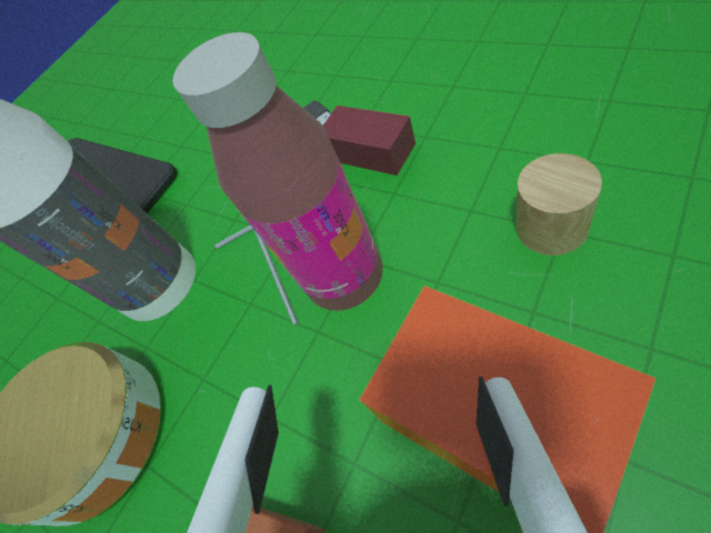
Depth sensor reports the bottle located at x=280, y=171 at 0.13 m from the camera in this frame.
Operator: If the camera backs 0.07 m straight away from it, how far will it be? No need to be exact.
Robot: 0.2 m
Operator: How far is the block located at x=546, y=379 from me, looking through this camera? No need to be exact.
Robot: Around 0.13 m
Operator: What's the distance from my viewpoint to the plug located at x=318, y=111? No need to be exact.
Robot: Around 0.27 m
